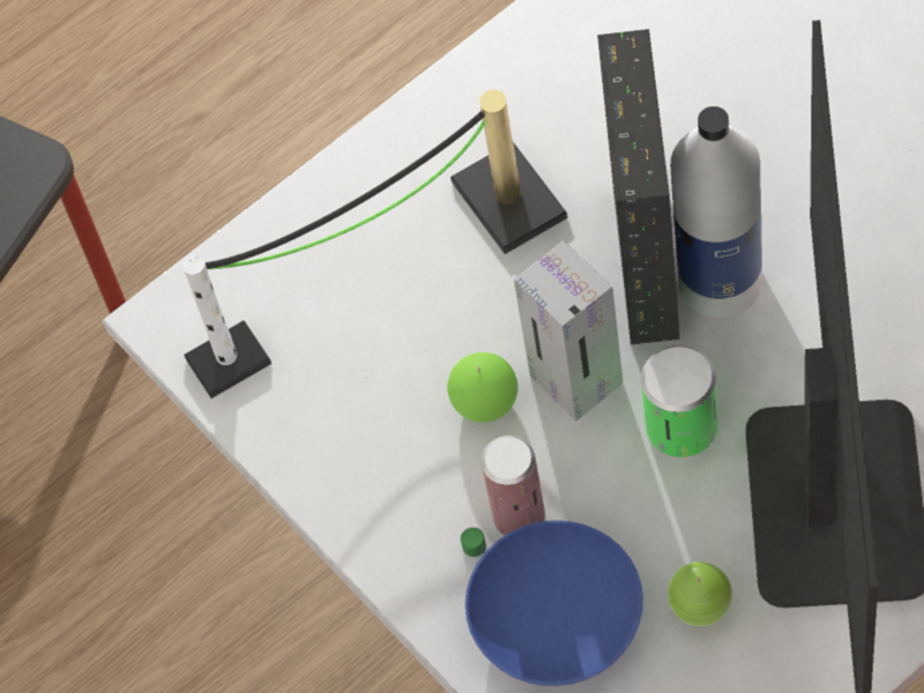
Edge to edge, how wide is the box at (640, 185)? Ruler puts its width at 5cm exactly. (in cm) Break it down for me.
Real span ≈ 5.0 cm (given)
No estimate is needed, so the answer is 5.0 cm.
